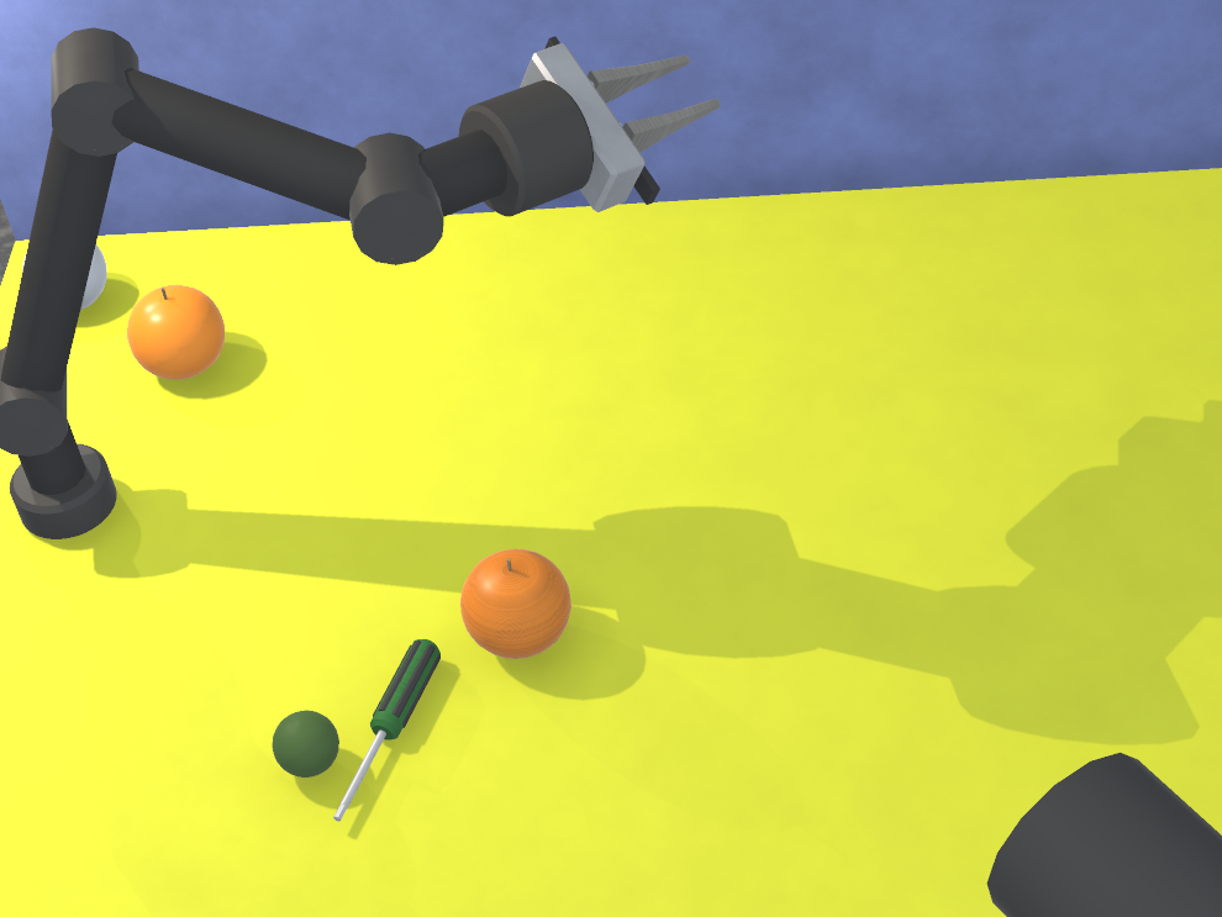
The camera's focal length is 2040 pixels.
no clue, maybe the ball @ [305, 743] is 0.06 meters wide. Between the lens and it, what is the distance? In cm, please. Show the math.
True span ≈ 4.1 cm
Endpoints: (273, 744), (338, 744)
Apparent span = 338 - 273 = 65 px
Depth = focal length · true span / apparent span = 2040 · 4.1 / 65 = 128.7 cm
